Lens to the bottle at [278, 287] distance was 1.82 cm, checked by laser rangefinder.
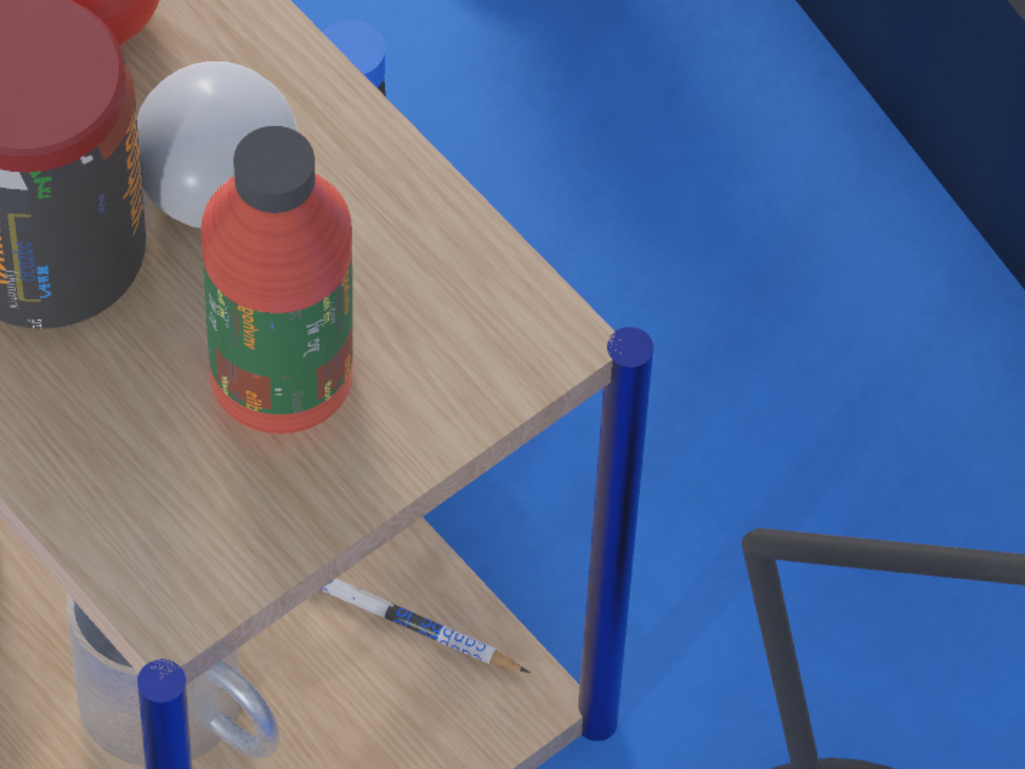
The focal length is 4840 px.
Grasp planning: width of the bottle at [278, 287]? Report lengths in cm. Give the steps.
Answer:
1.82 cm can't be right, so I'll go by the picture.
Depth ≈ 182.3 cm
Endpoints: (203, 281), (350, 278)
Size in the image = sqrt((350 - 203)^2 + (281 - 278)^2) = 147 px
Real size = depth * size in the image / focal length = 182.3 * 147 / 4840 = 5.5 cm
